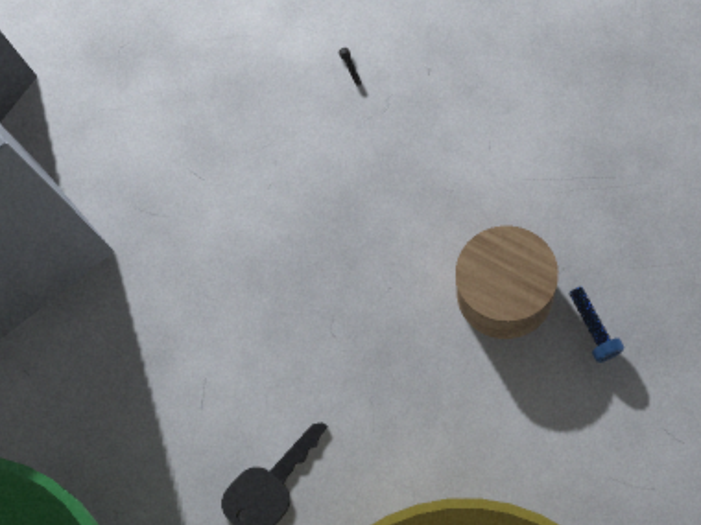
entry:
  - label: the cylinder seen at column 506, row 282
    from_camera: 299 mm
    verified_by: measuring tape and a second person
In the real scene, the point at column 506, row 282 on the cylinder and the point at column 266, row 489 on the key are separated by 110 mm, point to point.
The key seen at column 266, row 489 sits 301 mm from the camera.
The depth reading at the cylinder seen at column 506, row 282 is 299 mm.
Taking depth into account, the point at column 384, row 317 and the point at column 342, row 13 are 141 mm apart.
